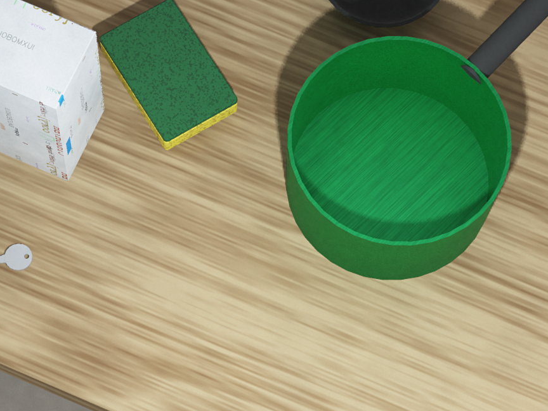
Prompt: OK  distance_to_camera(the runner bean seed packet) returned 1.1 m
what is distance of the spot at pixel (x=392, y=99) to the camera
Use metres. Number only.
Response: 1.71

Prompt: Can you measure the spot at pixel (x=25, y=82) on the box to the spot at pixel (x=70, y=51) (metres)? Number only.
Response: 0.04

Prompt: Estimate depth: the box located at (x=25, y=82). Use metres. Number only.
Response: 1.55

